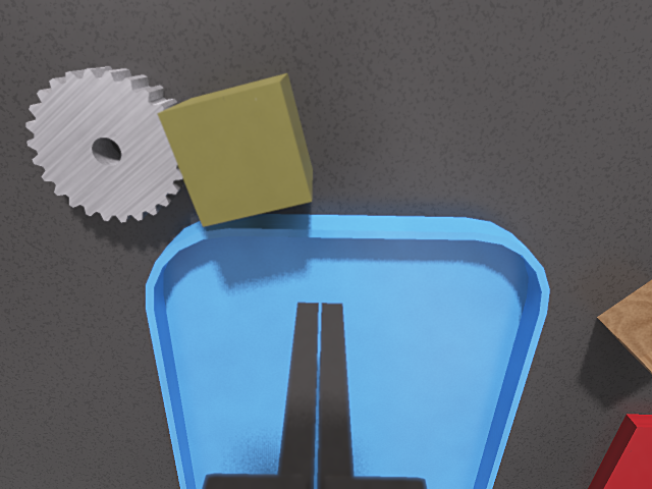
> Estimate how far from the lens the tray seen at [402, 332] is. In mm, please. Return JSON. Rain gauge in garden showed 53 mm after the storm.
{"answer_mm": 172}
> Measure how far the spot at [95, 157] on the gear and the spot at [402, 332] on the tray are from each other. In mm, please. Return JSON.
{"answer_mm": 128}
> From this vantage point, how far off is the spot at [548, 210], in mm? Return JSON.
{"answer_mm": 153}
